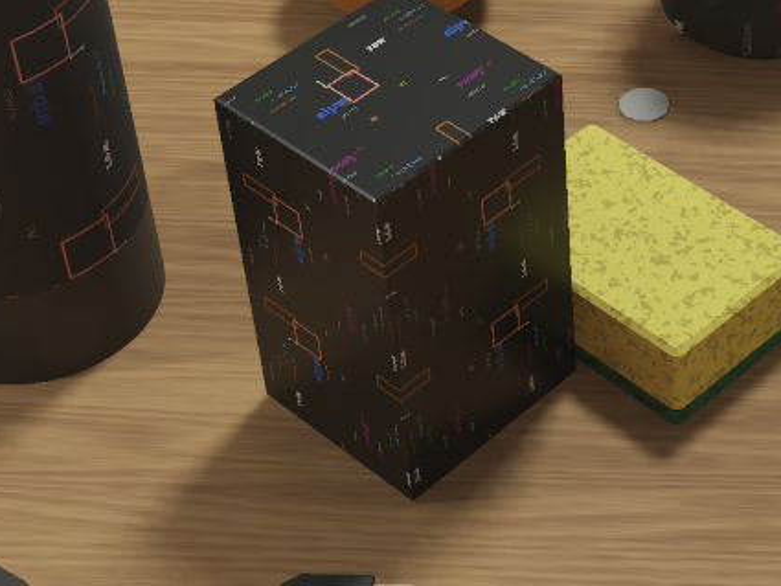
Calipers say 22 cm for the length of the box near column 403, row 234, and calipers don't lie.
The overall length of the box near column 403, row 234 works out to 22 cm.
